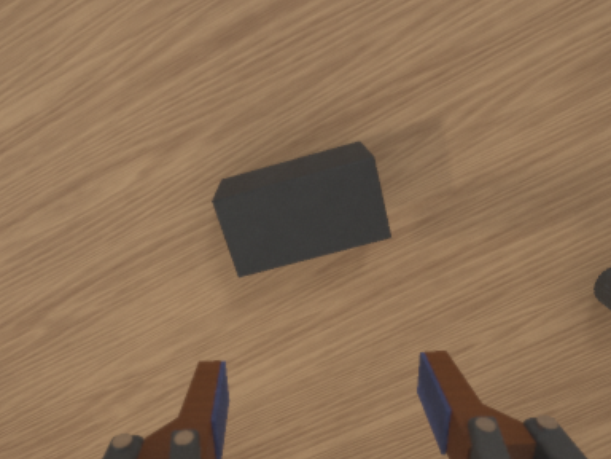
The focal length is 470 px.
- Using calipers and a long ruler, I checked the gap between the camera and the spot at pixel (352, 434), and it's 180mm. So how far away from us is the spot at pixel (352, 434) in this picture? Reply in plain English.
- Measured from the camera, the spot at pixel (352, 434) is 180mm away.
